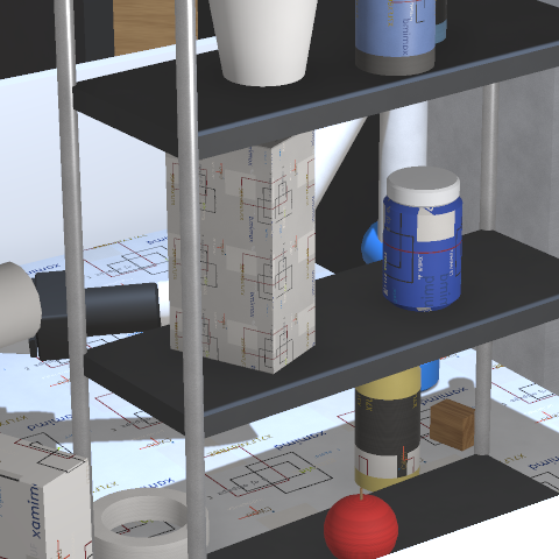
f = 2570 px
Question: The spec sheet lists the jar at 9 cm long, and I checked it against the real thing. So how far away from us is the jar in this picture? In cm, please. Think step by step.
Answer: Real span ≈ 9.0 cm (as stated)
Opposite edges: (421, 311), (423, 167)
Apparent span = √((423 - 421)² + (311 - 167)²) = 144 px
Distance = focal length · real span / apparent span = 2570 · 9.0 / 144 = 160.6 cm
